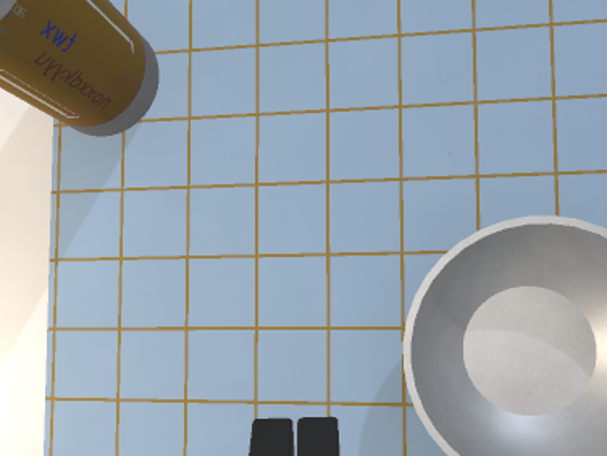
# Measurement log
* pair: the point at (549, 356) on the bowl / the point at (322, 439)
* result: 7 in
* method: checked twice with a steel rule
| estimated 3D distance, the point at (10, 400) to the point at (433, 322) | 9 in |
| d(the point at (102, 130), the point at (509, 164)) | 8 in |
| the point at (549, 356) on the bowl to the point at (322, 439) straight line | 7 in |
